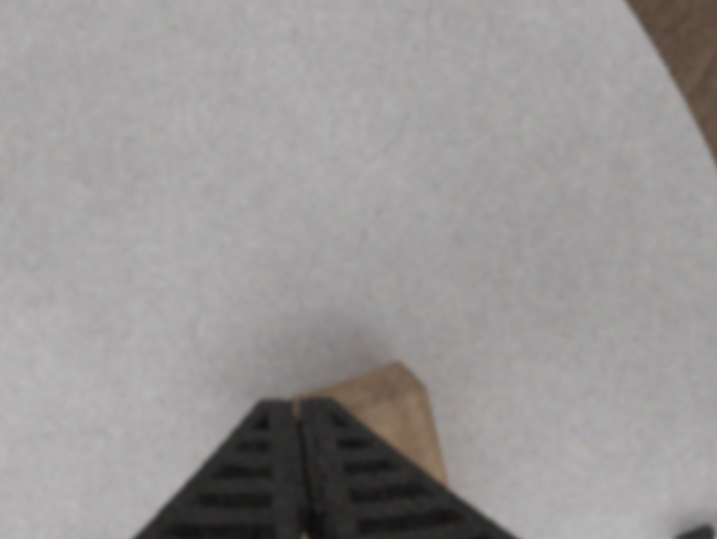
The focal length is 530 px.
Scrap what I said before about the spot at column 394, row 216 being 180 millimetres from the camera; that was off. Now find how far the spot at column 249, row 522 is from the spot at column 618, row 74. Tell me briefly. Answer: Approximately 187 millimetres.
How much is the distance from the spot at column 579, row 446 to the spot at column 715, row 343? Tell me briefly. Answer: Approximately 84 millimetres.
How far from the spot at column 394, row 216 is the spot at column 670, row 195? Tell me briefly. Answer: 120 millimetres or so.
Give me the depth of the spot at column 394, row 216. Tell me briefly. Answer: Close to 160 millimetres.
